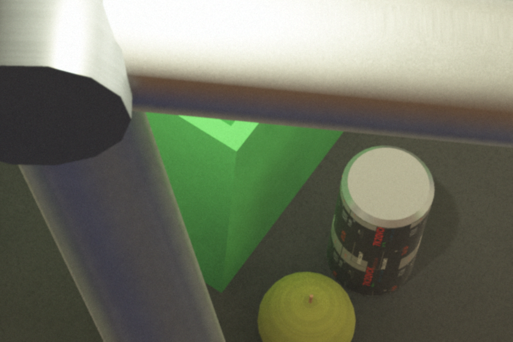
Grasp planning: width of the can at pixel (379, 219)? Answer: 0.2 ft
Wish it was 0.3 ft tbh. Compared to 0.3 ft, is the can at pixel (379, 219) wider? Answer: No
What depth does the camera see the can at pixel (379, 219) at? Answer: 4.4 ft
